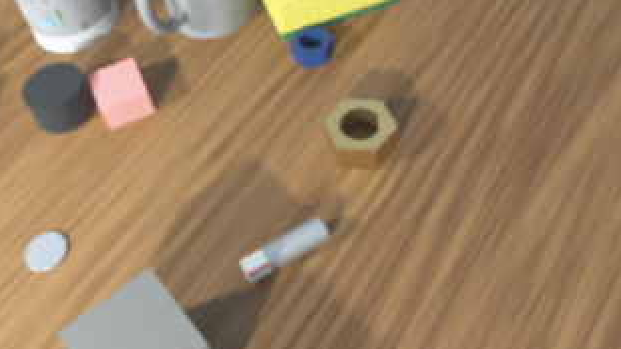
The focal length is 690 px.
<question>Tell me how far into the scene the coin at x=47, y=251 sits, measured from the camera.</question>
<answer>About 404 mm</answer>
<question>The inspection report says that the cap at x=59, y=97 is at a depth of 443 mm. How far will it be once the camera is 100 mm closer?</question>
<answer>343 mm</answer>
